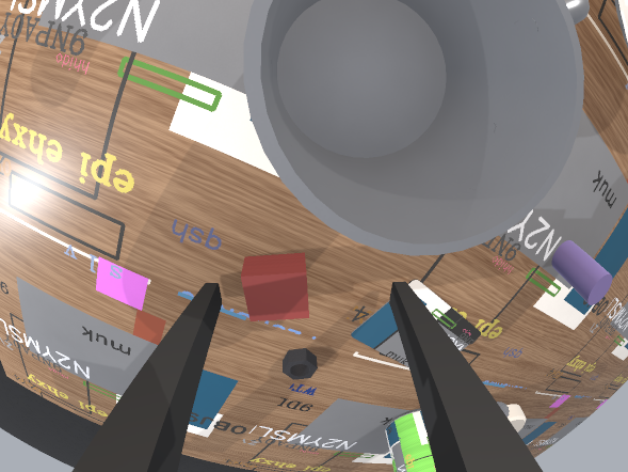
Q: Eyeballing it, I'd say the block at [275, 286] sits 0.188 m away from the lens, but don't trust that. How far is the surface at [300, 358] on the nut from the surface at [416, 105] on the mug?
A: Close to 0.152 m.
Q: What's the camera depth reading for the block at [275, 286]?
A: Looks like 0.145 m.
